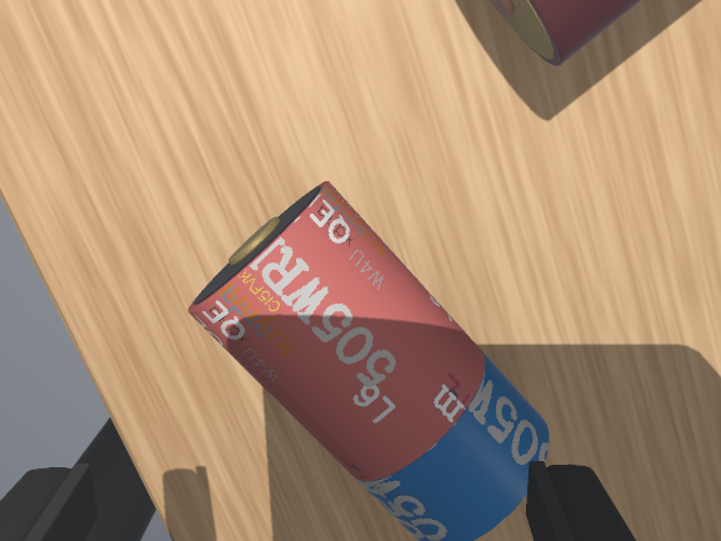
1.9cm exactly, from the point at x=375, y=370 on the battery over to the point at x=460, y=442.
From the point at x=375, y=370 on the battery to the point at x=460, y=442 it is 1.9cm.
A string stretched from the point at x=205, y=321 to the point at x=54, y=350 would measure 110.1cm.
